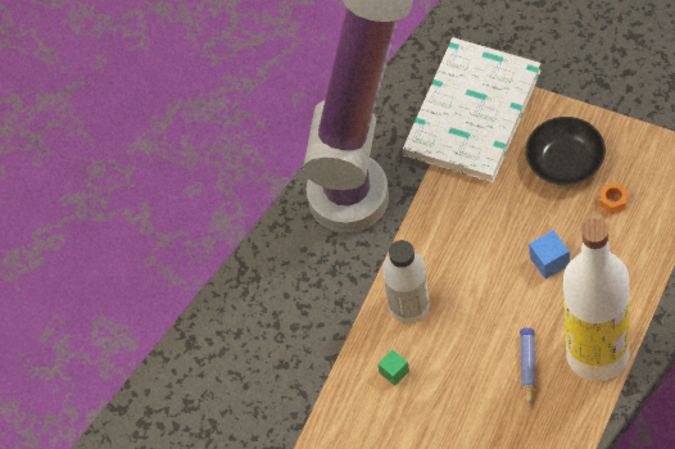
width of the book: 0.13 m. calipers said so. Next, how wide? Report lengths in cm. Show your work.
True size ≈ 13.0 cm, as given
No estimate is needed, so the answer is 13.0 cm.
